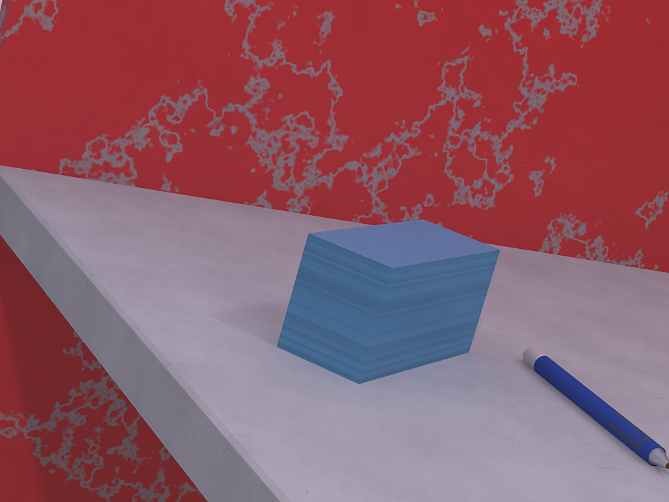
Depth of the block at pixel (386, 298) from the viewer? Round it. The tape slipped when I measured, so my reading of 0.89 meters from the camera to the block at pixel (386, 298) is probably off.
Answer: Approximately 0.71 meters
